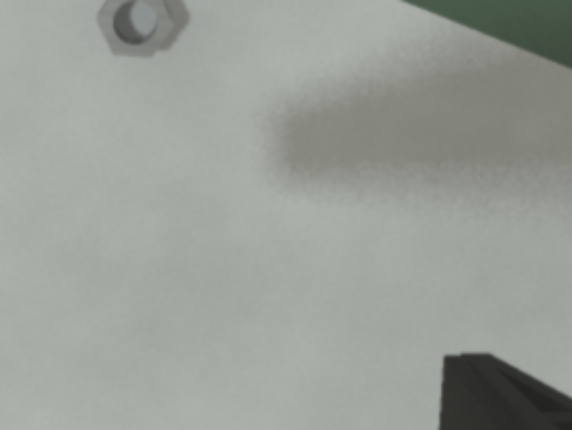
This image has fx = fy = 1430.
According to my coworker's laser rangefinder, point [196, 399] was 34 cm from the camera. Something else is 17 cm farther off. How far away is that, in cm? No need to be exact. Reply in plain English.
Going by the figure you gave, it's 51 cm.
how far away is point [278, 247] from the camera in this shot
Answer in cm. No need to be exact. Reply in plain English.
Depth: 33 cm.
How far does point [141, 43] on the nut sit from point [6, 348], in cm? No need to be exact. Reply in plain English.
Straight line: 8 cm.
